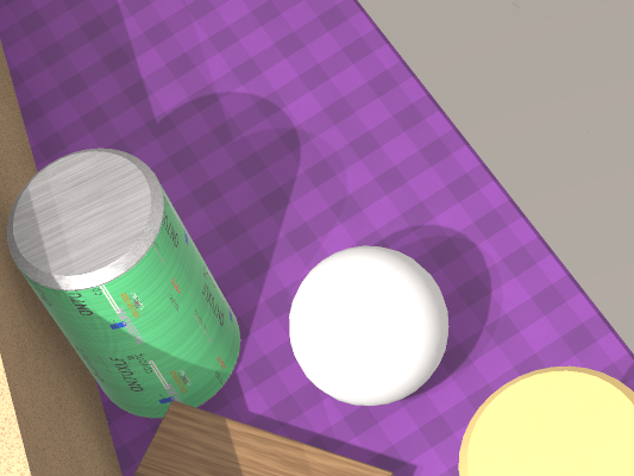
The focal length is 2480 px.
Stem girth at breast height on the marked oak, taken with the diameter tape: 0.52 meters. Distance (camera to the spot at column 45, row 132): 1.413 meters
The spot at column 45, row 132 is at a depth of 1.413 meters.
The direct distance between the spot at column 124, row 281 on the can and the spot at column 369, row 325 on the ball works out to 0.122 meters.
